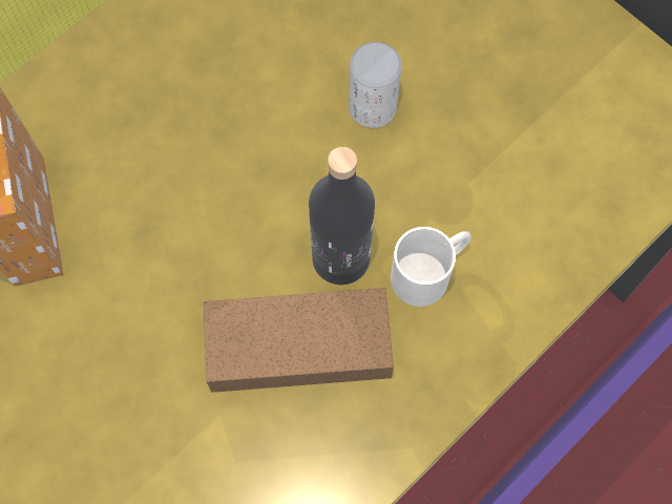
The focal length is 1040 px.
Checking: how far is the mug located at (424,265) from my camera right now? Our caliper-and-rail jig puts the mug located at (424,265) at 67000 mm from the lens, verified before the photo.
That 67000 mm doesn't fit this picture. I'd estimate 1355 mm.

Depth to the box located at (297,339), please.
About 1264 mm

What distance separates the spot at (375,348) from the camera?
About 1260 mm

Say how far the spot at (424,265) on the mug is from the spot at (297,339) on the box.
About 207 mm

